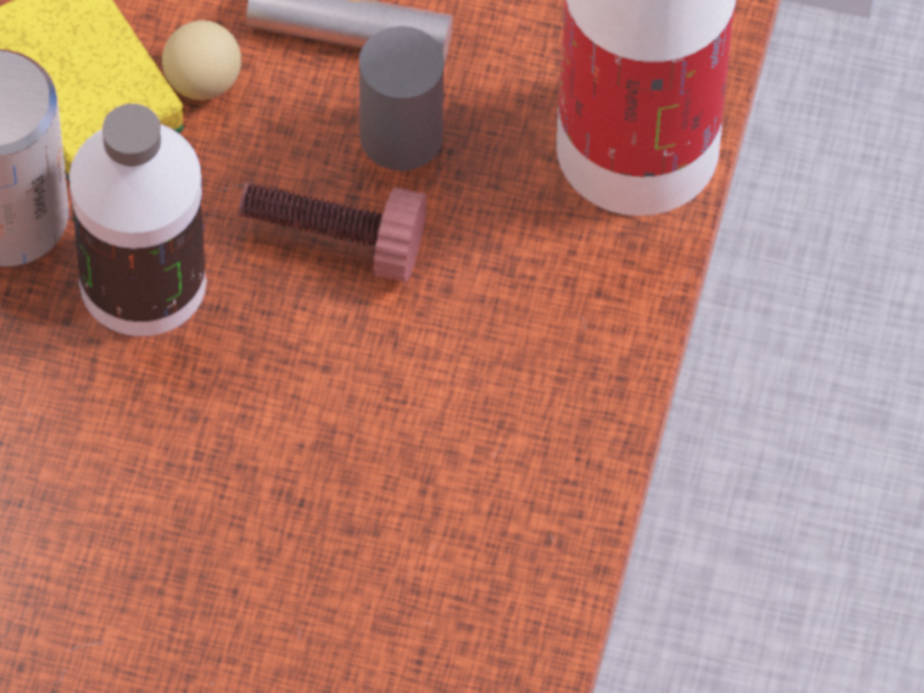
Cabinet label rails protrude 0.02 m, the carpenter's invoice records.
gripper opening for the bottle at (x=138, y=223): 0.07 m
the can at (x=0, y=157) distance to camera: 2.69 m
